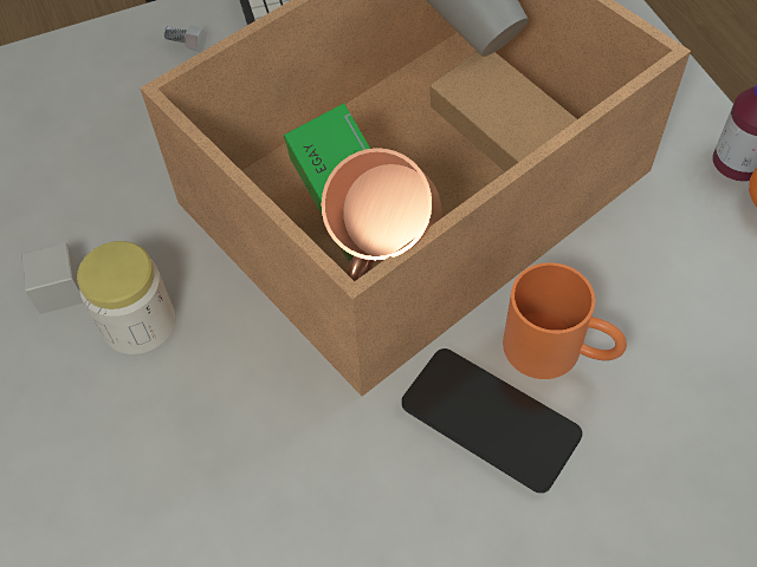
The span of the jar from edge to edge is 6.9cm.
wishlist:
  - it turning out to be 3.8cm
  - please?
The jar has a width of 6.9cm.
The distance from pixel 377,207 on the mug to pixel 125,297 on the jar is 23.2cm.
